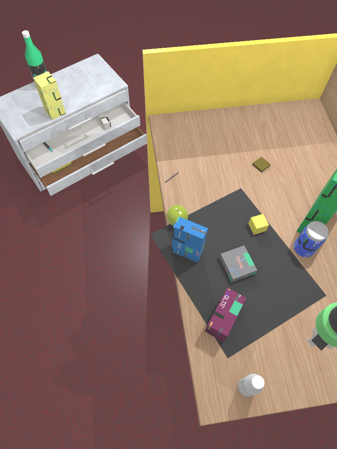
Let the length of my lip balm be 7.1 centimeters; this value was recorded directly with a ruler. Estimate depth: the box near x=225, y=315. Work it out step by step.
Physical size ≈ 13.8 cm
Opposite edges: (214, 336), (237, 293)
Apparent size = sqrt((237 - 214)^2 + (336 - 293)^2) = 49 px
Focal length ≈ 380 px
Distance from the camera = focal length * physical size / apparent size = 380 * 13.8 / 49 = 107.0 cm
